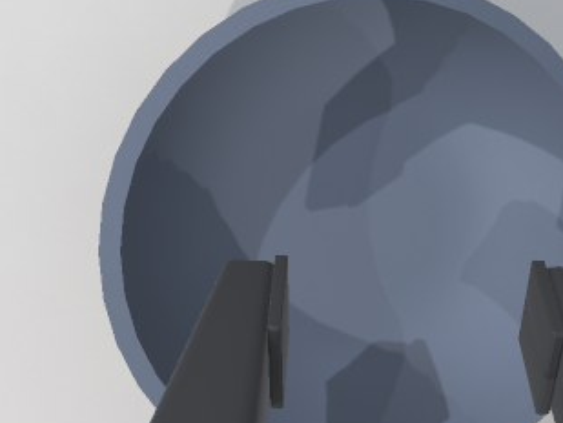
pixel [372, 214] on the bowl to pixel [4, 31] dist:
66 mm
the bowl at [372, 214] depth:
143 mm
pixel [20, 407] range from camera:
146 mm
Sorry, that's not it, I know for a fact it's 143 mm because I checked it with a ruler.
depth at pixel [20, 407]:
143 mm
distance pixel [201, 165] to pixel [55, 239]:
27 mm
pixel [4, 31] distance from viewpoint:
131 mm
